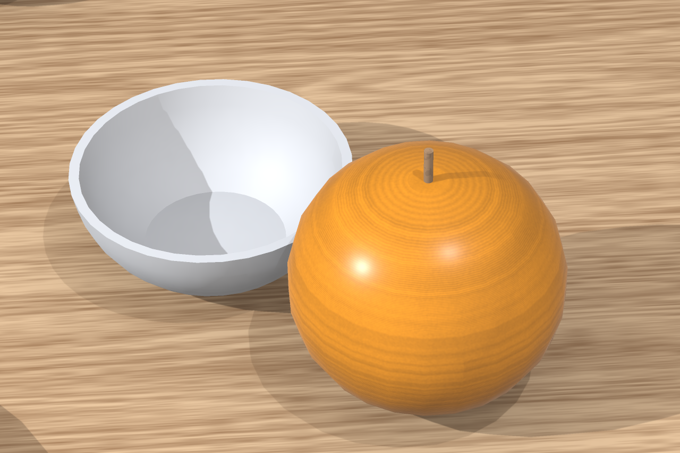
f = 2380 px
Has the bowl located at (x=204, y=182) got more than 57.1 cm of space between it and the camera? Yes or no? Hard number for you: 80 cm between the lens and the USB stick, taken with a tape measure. yes
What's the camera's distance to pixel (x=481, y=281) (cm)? 61.7
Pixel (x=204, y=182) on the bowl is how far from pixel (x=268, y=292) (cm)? 4.8
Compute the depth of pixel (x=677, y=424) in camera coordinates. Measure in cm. 65.9
